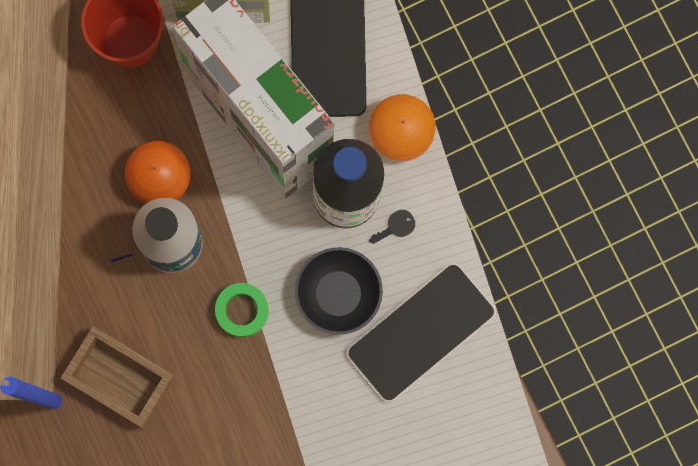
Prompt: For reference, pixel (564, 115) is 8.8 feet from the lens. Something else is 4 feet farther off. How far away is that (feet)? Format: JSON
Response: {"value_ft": 12.8}

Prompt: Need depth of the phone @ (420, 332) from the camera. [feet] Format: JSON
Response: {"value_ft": 6.7}

